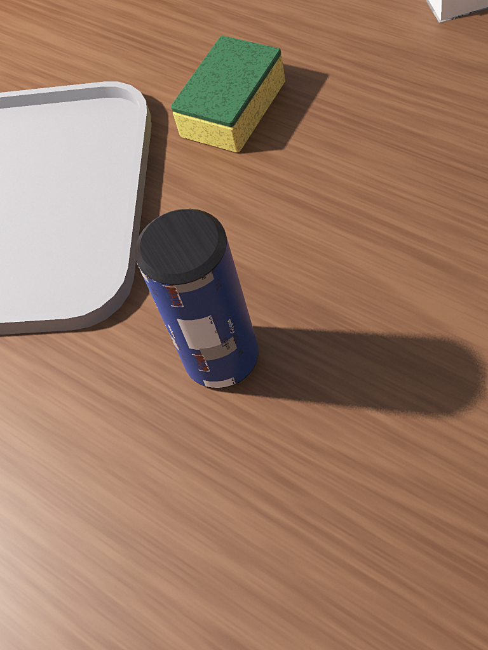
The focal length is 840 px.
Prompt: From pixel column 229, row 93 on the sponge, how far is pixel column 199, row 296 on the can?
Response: 10.1 in

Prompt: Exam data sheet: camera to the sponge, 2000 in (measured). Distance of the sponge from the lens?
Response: 2000 in can't be right. It looks like about 26.4 in.

